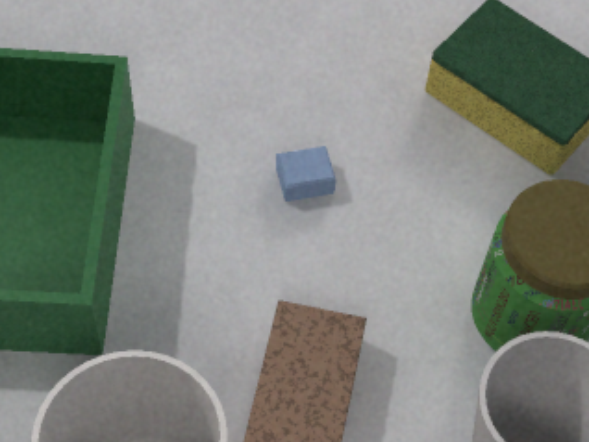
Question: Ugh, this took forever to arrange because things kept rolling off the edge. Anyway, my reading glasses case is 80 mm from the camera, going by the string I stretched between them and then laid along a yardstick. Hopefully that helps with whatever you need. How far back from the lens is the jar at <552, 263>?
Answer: About 592 mm

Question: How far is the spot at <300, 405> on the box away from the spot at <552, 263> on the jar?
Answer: About 150 mm

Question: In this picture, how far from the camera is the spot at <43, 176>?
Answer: About 716 mm

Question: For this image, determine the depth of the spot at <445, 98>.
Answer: About 755 mm

